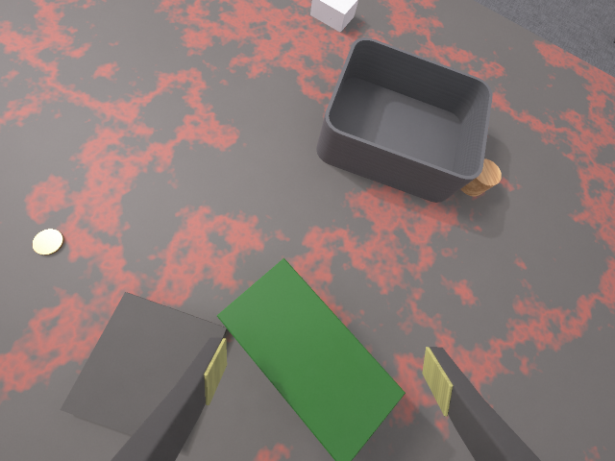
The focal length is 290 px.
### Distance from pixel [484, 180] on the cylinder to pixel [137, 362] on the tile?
294 mm

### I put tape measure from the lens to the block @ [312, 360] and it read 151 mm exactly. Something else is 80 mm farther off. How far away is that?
231 mm

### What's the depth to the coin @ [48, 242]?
204 mm

